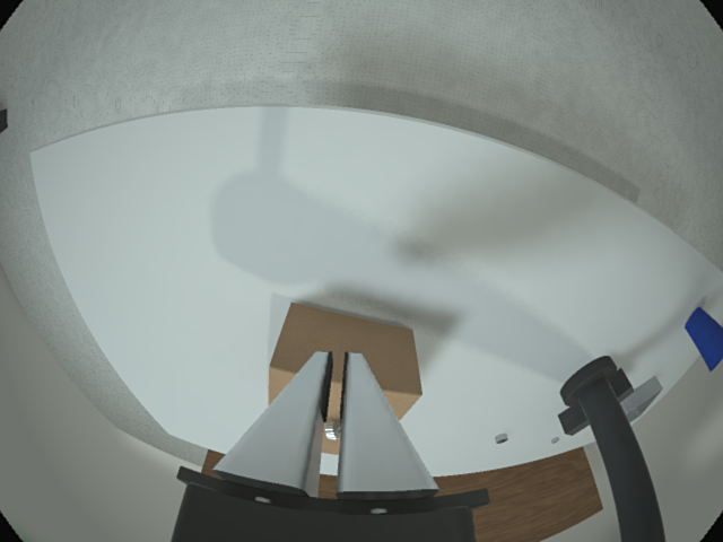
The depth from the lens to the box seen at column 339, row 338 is 7 inches.
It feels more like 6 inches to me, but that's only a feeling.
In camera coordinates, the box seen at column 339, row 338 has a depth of 7 inches.
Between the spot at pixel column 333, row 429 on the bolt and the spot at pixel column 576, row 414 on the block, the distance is 16 inches.
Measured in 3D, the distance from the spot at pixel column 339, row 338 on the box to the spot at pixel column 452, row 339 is 4 inches.
